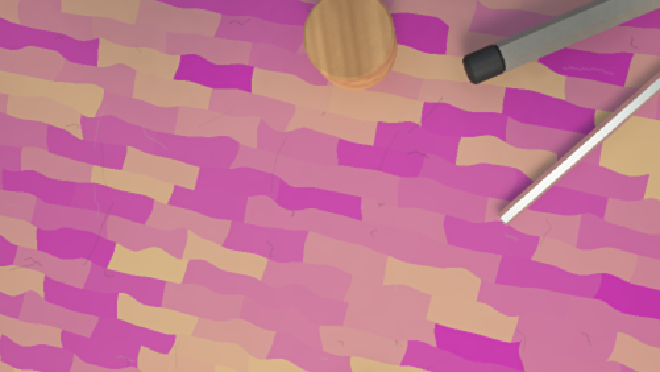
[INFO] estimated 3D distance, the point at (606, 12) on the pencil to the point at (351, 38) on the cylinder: 3 inches.
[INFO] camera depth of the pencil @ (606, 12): 7 inches.
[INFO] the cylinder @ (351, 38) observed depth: 7 inches.
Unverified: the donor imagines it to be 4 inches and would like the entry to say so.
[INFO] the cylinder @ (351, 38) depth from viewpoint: 7 inches.
